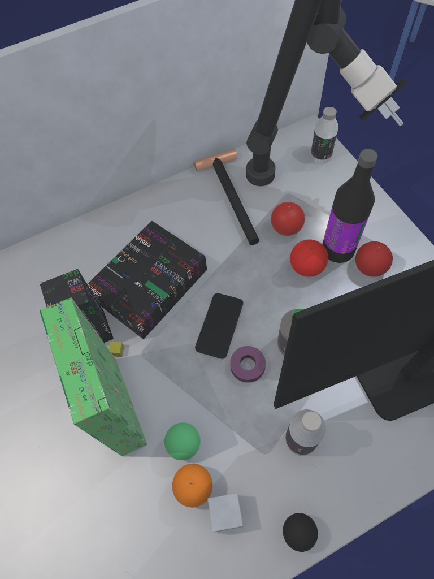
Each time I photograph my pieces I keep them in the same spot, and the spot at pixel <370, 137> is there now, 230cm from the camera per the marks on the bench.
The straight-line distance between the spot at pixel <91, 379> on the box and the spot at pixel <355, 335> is 37.8cm.
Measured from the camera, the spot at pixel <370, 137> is 230cm away.
